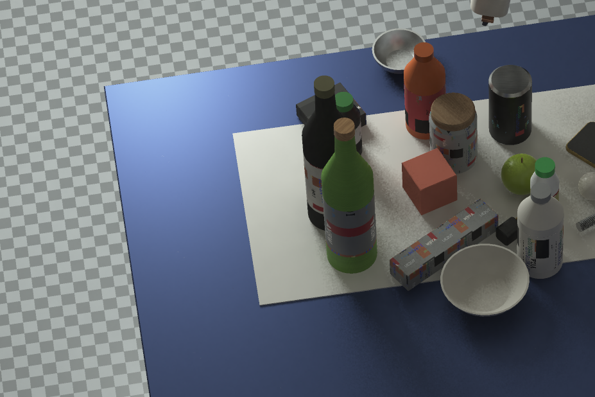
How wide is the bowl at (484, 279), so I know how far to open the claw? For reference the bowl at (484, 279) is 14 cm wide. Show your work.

Physical span = 14.0 cm, as given
There's nothing to calculate: the width is 14.0 cm.
